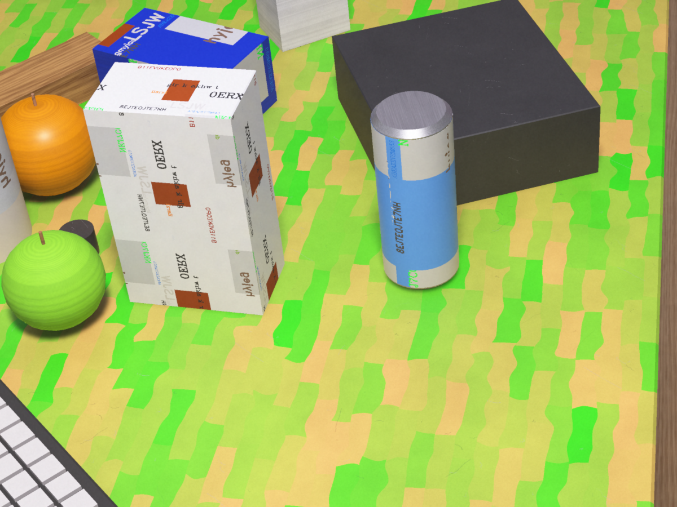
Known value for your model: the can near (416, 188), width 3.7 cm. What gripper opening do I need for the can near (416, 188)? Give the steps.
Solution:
Actual span: about 3.7 cm (as stated)
No estimate is needed, so the answer is 3.7 cm.
